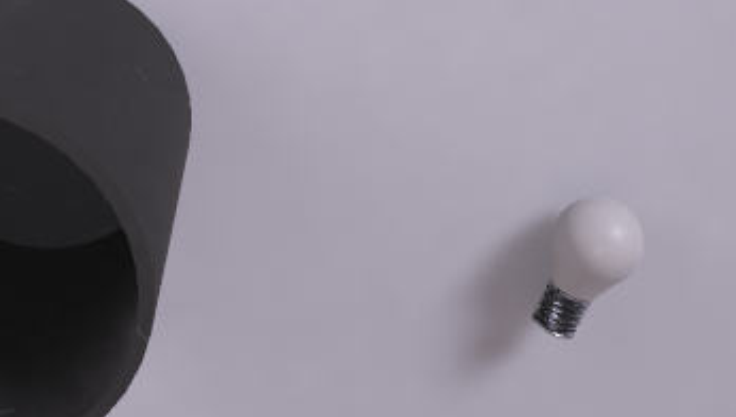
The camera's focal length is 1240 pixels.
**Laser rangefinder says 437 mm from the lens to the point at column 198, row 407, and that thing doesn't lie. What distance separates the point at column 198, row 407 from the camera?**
Depth: 437 mm.

